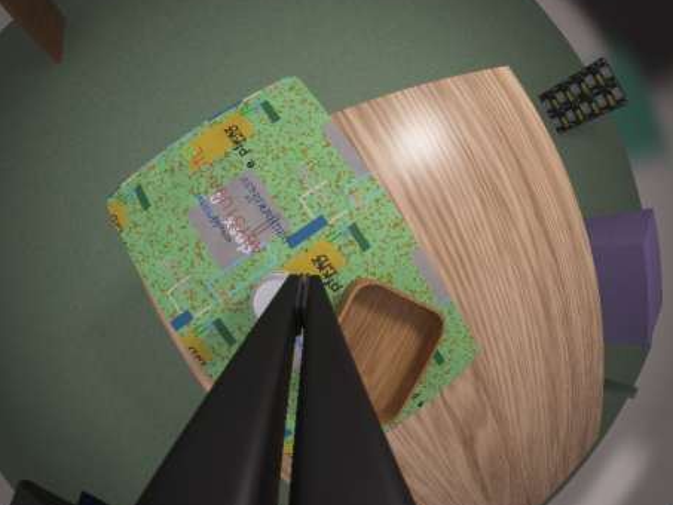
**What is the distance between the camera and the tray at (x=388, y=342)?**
0.399 meters

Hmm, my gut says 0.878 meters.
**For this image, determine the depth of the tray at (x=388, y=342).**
0.399 meters

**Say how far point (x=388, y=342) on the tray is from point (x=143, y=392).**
1.346 meters

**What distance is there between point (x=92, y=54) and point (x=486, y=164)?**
2.306 meters

